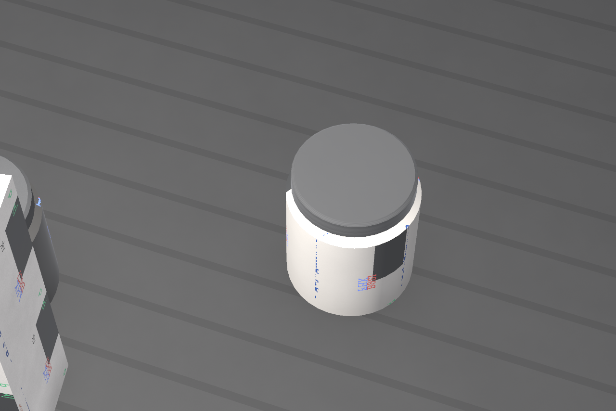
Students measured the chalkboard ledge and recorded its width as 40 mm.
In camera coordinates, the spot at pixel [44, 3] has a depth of 1044 mm.
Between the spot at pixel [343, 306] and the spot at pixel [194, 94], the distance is 215 mm.
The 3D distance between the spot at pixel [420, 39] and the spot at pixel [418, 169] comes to 119 mm.
